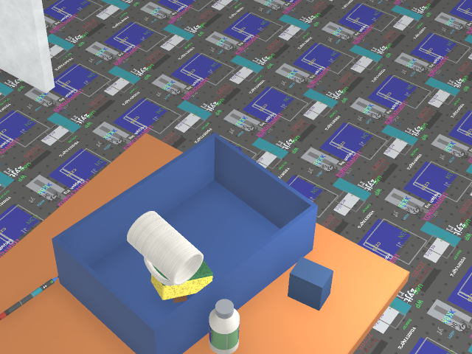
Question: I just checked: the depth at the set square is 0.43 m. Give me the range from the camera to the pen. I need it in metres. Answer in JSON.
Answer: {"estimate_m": 1.66}

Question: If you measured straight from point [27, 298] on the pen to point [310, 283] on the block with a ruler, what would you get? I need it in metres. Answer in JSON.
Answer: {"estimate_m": 0.49}

